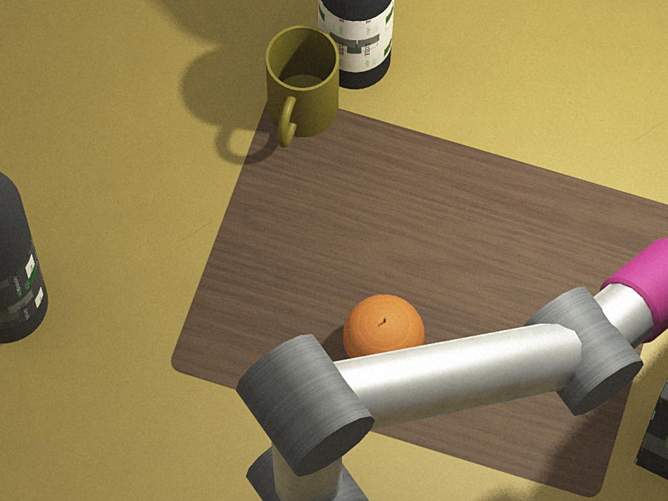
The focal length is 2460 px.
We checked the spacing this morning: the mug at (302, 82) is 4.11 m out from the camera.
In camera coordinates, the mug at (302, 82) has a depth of 4.11 m.
